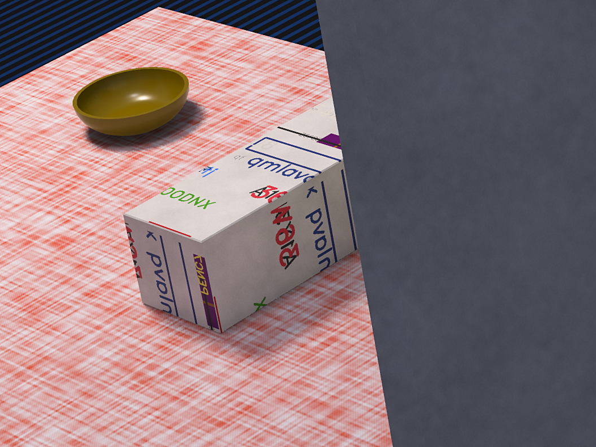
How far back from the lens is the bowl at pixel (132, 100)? 184.8 cm
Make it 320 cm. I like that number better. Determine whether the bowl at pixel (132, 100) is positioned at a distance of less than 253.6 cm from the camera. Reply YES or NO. YES
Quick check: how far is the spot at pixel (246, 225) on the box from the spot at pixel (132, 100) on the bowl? 33.9 cm
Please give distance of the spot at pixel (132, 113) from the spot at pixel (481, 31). 84.7 cm
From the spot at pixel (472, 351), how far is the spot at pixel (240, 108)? 79 cm
